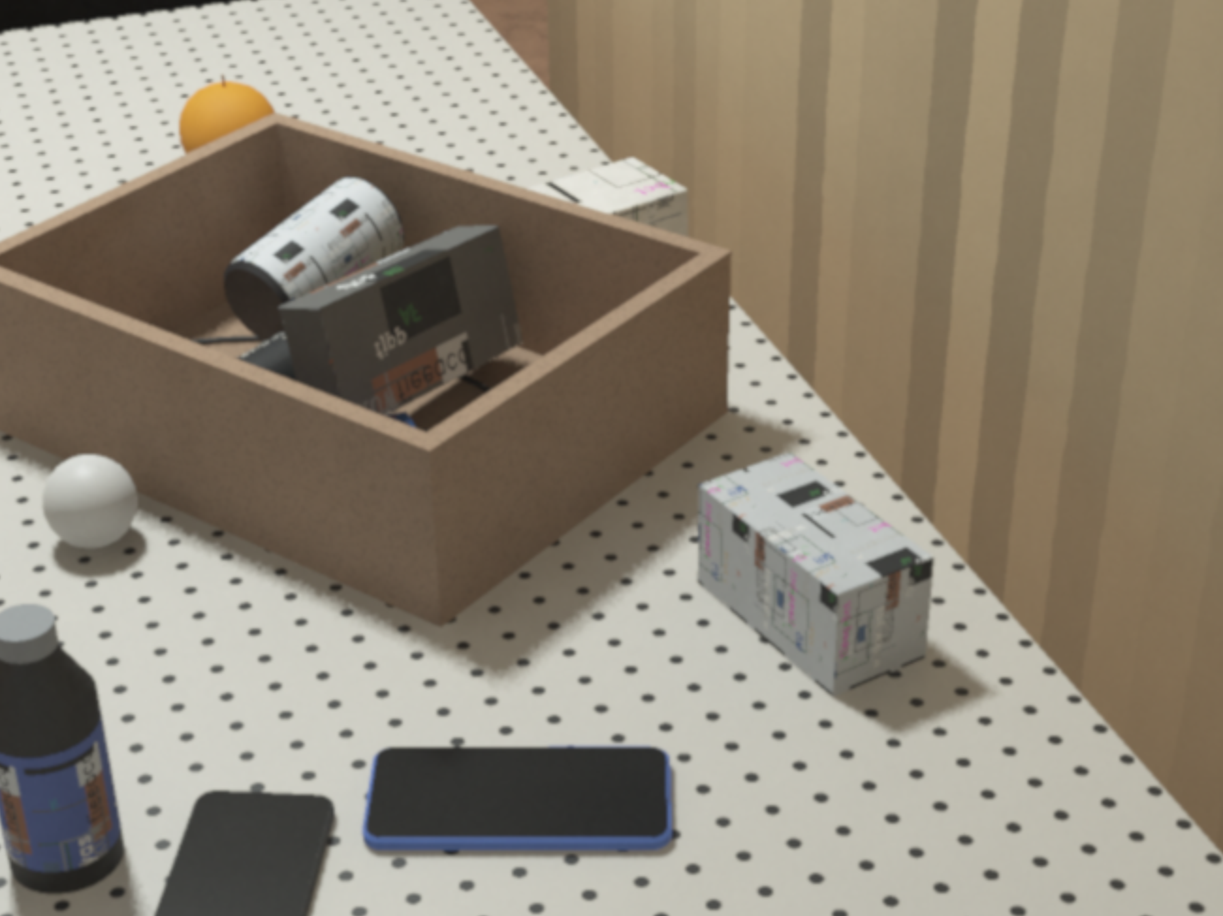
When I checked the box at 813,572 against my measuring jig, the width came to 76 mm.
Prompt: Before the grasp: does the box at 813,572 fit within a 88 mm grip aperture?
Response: Yes.

